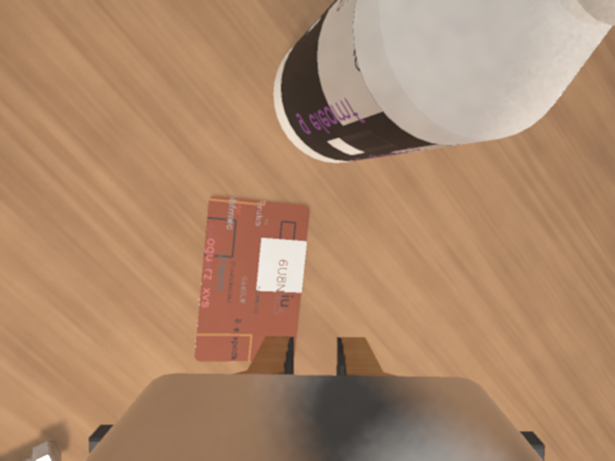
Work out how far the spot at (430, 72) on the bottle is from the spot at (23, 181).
They're about 0.183 metres apart.
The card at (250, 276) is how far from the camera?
About 0.24 metres.
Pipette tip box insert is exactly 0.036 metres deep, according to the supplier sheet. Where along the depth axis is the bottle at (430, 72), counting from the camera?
Estimated at 0.12 metres.
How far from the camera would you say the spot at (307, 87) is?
Close to 0.185 metres.
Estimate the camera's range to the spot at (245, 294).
The depth is 0.24 metres.
